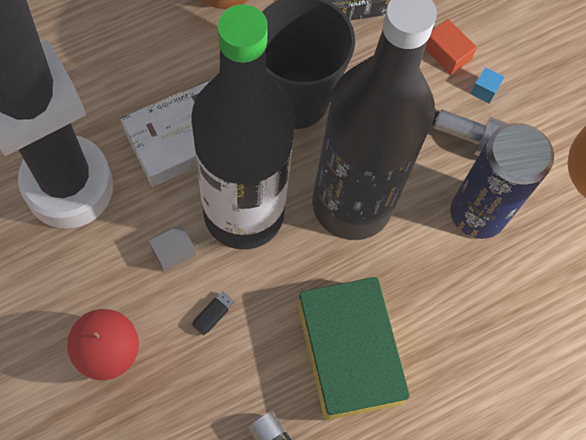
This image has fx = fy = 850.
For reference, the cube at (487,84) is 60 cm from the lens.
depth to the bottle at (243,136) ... 43 cm
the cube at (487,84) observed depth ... 60 cm
